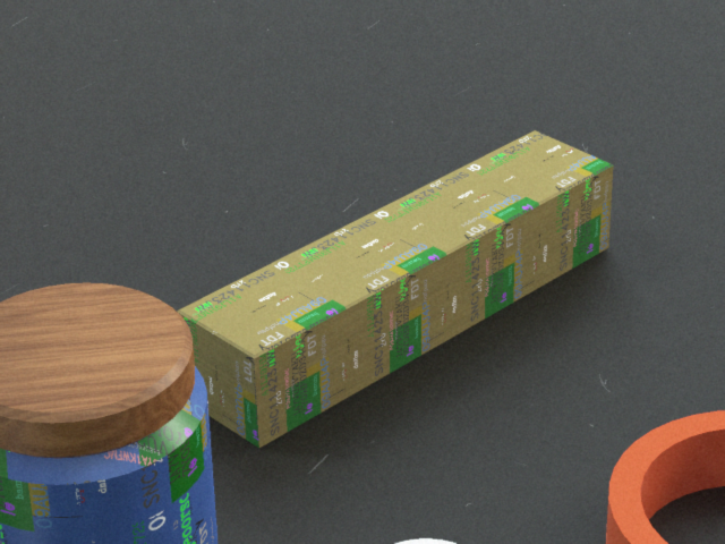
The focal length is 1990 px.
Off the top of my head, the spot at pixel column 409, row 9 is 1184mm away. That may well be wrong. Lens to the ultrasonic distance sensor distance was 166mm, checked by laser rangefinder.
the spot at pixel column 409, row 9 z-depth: 990mm
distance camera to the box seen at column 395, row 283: 705mm
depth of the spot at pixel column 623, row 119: 887mm
